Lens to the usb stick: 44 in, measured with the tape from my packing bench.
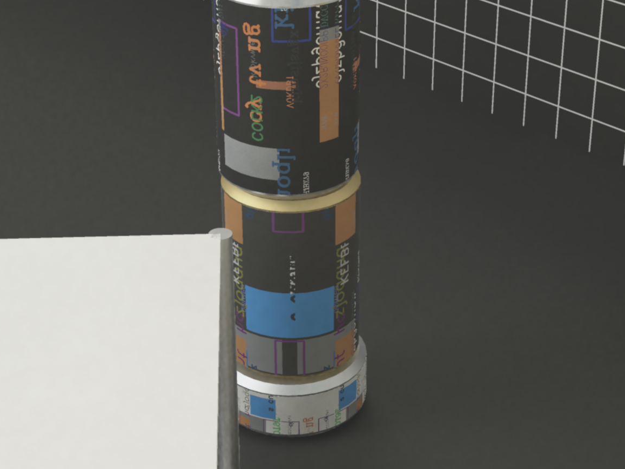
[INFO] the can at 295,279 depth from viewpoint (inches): 32.2
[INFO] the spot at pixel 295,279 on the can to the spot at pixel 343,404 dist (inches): 3.5
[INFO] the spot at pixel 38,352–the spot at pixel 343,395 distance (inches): 12
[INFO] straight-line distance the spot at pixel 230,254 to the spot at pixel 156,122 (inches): 22.5
